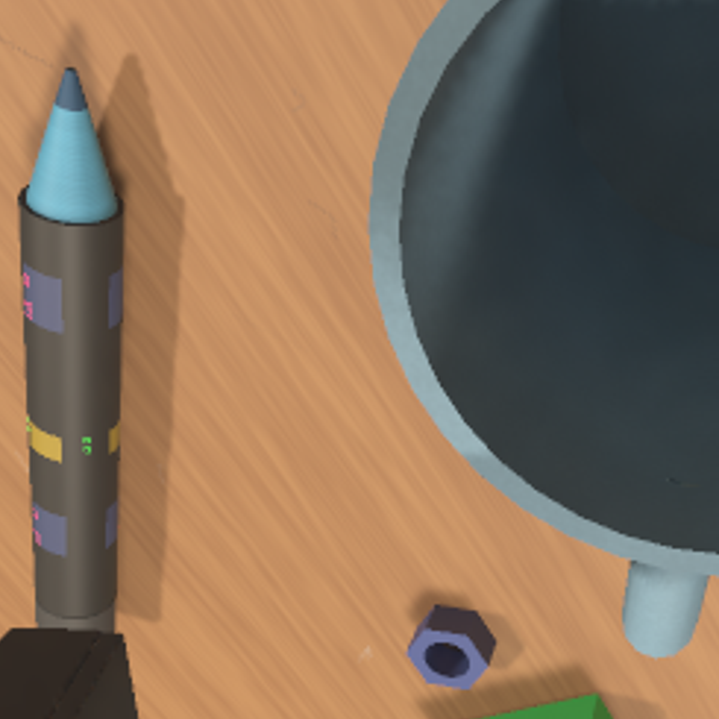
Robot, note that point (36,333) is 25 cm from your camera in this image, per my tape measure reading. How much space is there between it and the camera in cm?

25 cm

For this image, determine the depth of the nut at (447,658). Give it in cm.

28 cm

